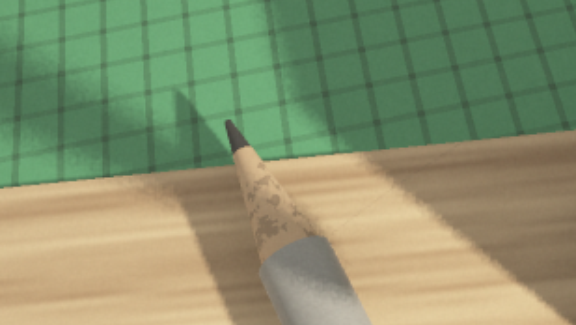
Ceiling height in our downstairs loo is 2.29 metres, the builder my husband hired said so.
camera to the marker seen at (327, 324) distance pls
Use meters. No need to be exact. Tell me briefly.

Around 0.18 metres.

